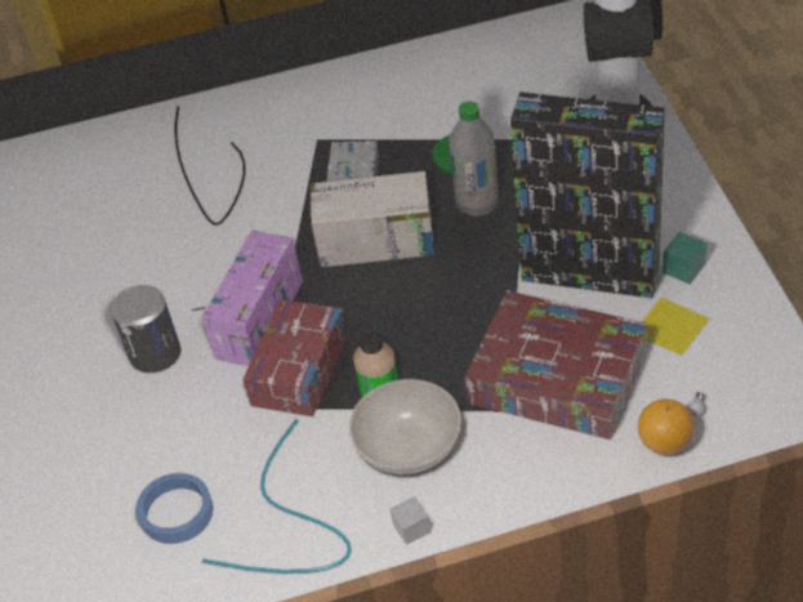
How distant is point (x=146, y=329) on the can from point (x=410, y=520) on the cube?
about 0.46 m

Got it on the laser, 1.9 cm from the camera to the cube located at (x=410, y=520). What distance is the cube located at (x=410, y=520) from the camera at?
1.9 cm can't be right. It looks like about 1.9 m.

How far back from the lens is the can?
about 2.04 m

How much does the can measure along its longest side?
about 0.13 m

